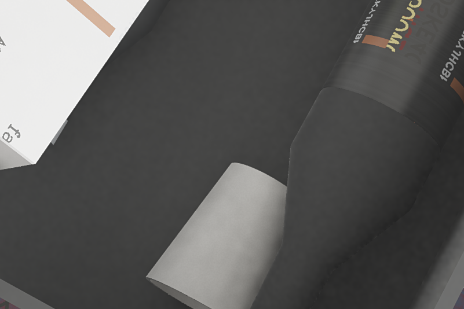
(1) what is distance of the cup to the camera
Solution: 60.8 cm
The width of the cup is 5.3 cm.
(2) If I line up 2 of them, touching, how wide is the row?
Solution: 10.6 cm
